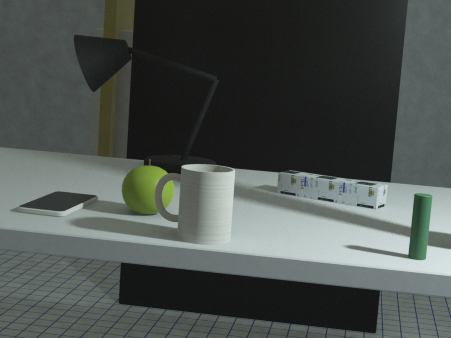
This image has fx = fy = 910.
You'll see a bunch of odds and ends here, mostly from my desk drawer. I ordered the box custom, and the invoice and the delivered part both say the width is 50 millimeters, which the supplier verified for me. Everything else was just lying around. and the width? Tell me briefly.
I'll go with the given 50 millimeters.
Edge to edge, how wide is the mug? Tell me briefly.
123 millimeters wide.
